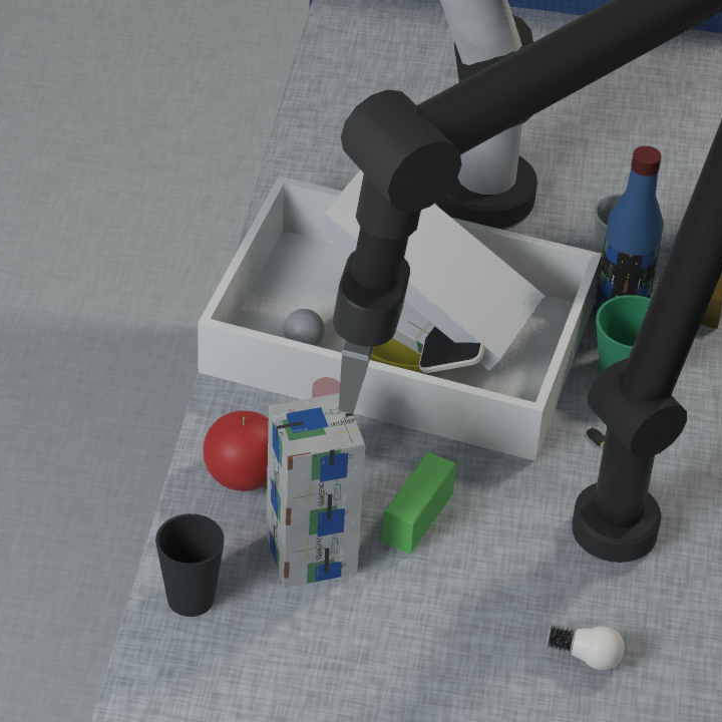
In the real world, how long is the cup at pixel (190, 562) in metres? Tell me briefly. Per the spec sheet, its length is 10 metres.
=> That 10 metres doesn't fit this picture. I'd estimate 0.1 metres.
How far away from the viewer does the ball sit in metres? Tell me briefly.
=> Somewhere near 2.5 metres.
